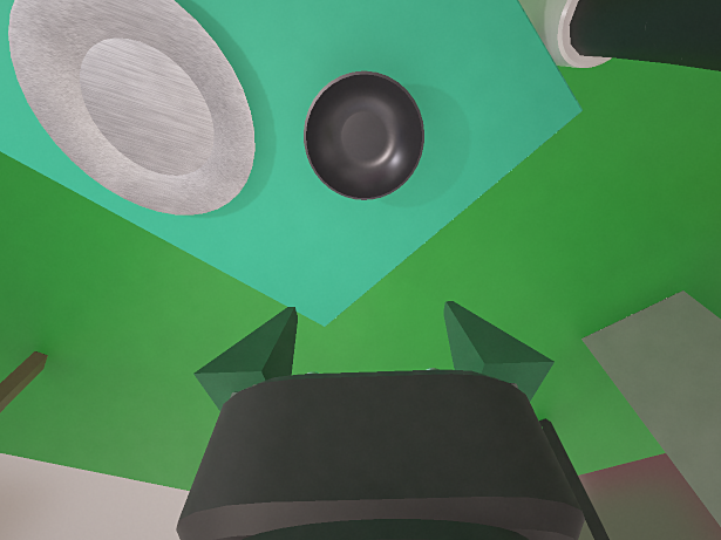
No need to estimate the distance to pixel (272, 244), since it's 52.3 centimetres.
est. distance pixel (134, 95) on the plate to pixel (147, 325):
180.3 centimetres
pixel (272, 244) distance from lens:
52.3 centimetres
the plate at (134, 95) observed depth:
37.7 centimetres
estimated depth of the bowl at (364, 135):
40.3 centimetres
